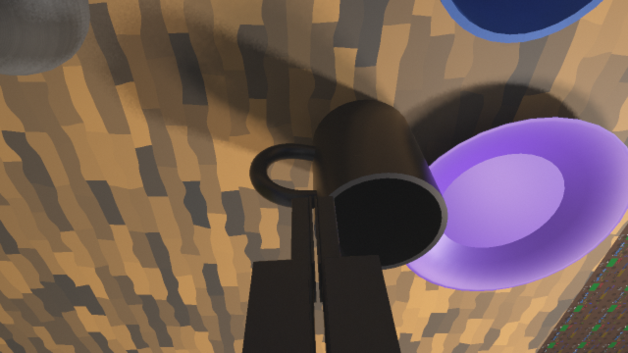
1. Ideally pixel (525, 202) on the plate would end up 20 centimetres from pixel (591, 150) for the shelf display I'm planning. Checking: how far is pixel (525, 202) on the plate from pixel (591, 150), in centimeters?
It comes to 5.7 centimetres.
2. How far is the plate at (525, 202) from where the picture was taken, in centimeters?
It's about 27.6 centimetres away.
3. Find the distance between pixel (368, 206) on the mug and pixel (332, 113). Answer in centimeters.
About 6.6 centimetres, straight-line.
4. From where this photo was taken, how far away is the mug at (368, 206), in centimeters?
Roughly 24.4 centimetres.
